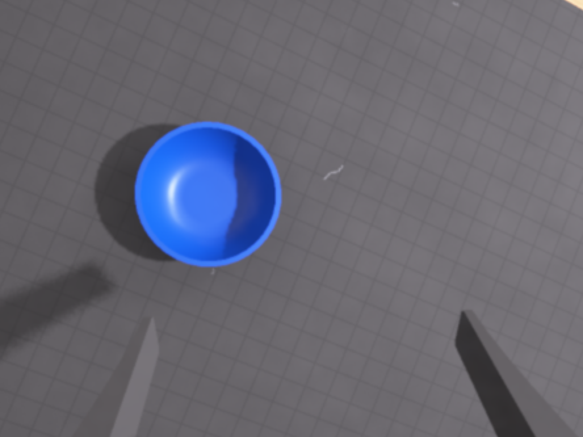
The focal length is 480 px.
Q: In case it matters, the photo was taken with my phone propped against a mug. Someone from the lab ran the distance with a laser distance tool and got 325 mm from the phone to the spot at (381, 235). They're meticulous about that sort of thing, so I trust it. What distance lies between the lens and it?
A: 325 mm from the camera.
